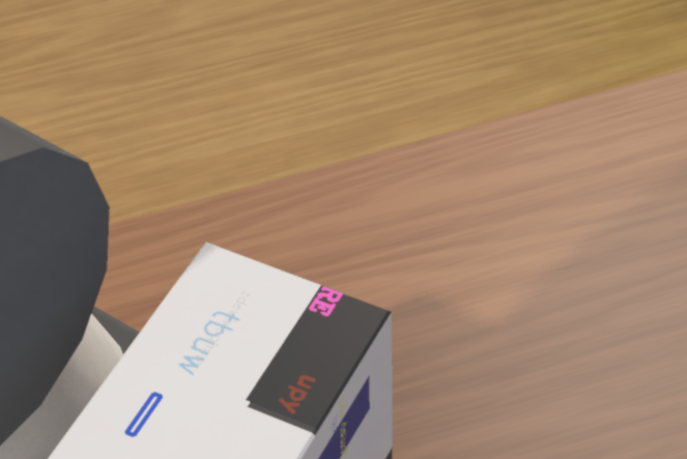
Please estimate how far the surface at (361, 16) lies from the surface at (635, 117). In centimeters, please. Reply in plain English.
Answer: roughly 103.2 cm
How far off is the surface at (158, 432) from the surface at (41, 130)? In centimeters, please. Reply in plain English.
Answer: My estimate is 142.6 cm.
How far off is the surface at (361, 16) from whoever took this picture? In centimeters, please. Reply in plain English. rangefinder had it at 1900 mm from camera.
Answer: 190 cm from the camera.
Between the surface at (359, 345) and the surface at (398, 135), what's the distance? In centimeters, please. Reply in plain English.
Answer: Straight line: 134.3 cm.
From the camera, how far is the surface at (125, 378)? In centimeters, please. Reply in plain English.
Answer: The camera is 44 cm from the surface at (125, 378).
